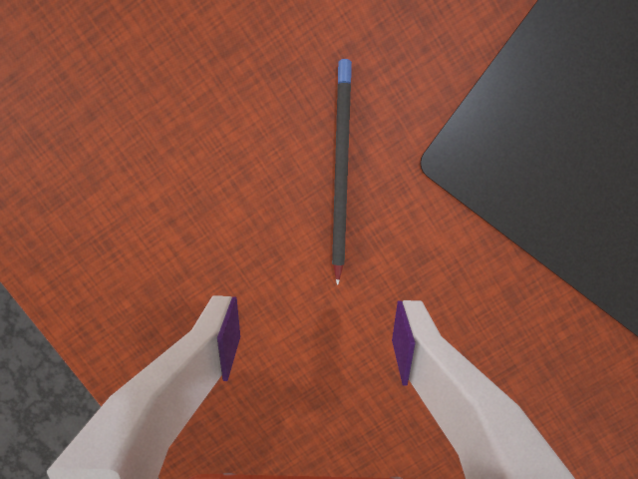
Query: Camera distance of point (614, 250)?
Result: 23.8 cm
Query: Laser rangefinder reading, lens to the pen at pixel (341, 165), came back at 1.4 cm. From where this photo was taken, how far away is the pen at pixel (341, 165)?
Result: About 22.5 cm, going by the photo. Is 1.4 cm a typo?
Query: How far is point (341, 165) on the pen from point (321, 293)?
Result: 8.5 cm
